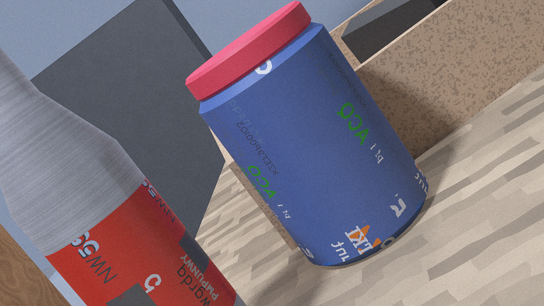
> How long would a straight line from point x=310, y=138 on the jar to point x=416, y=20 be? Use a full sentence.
The segment joining point x=310, y=138 on the jar and point x=416, y=20 has a length of 216 millimeters.
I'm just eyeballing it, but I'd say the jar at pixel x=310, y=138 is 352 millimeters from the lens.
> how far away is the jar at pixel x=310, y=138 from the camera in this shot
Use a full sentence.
The jar at pixel x=310, y=138 sits 346 millimeters from the camera.
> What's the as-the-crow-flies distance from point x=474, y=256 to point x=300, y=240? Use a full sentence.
As the crow flies, point x=474, y=256 to point x=300, y=240 is 110 millimeters.
